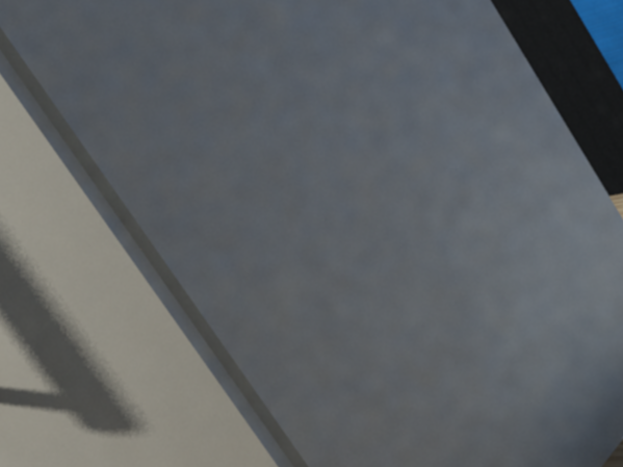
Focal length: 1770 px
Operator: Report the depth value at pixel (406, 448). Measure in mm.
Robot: About 797 millimeters.
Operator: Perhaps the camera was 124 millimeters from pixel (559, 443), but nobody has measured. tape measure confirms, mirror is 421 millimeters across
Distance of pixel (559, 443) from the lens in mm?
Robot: About 855 millimeters.
